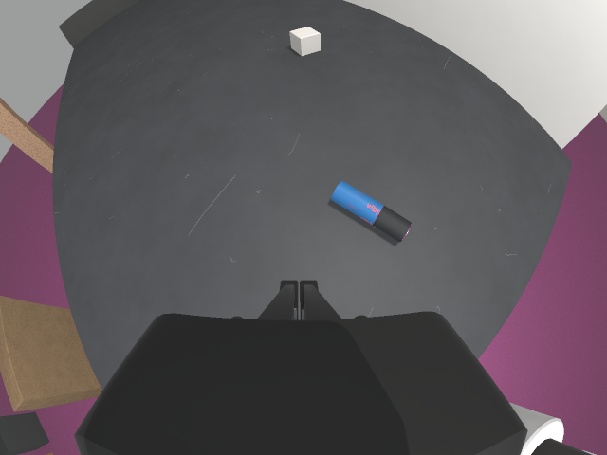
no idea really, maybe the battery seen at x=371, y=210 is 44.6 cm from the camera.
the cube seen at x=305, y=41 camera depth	25.8 cm
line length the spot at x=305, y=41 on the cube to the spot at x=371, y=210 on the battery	24.9 cm
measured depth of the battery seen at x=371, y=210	18 cm
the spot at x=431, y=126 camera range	22.8 cm
